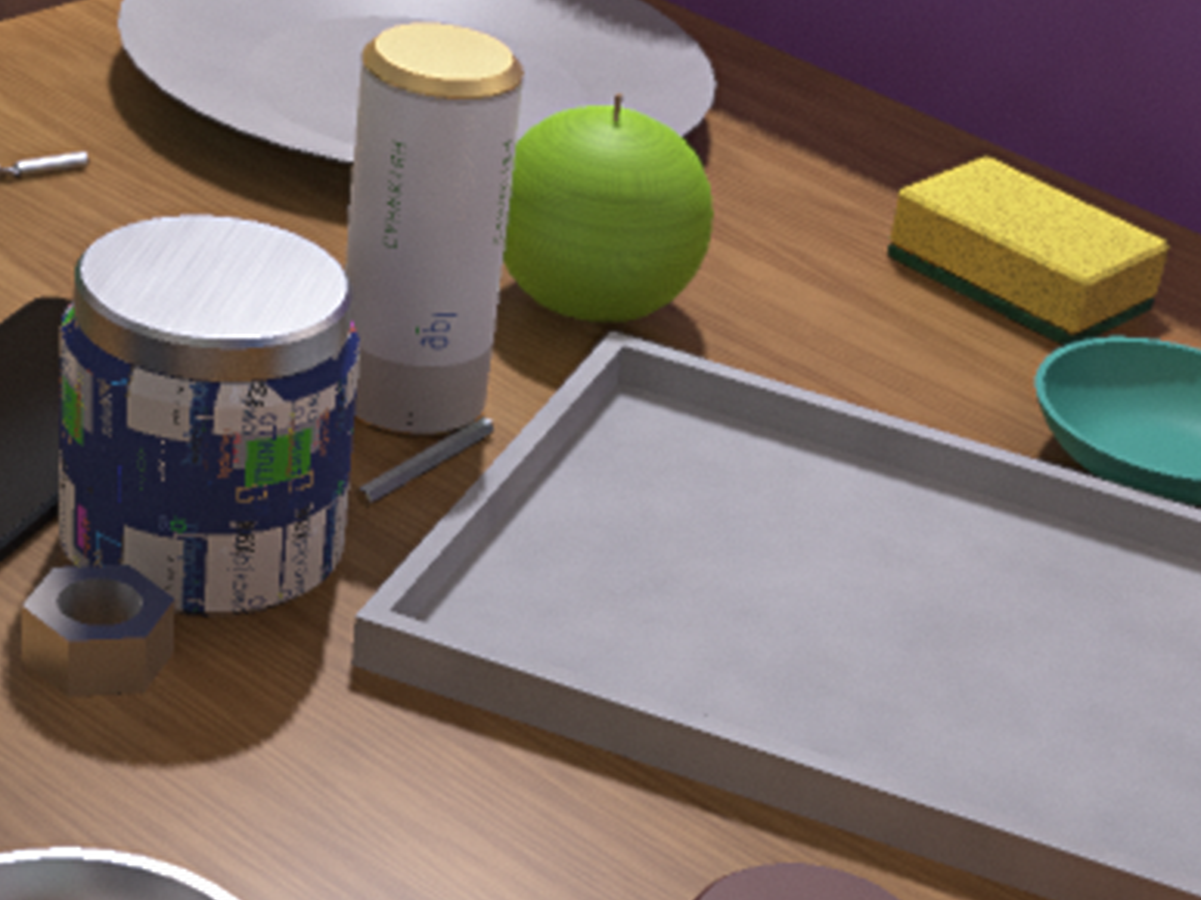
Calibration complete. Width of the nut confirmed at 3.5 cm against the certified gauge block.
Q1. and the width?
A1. 3.5 cm

